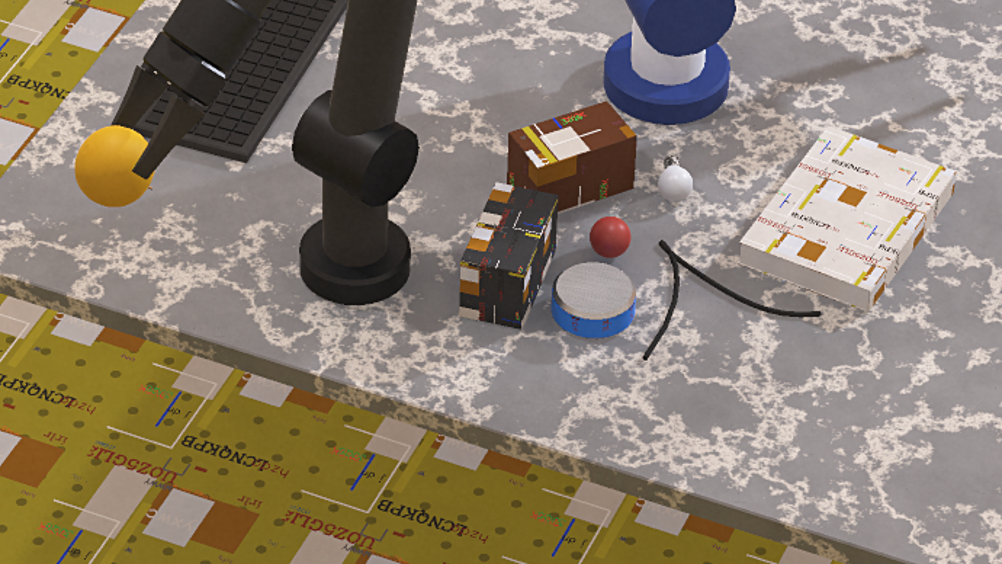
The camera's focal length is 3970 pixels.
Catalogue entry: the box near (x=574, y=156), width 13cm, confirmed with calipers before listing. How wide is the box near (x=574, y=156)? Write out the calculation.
Actual span = 13.0 cm, as given
No estimate is needed, so the answer is 13.0 cm.
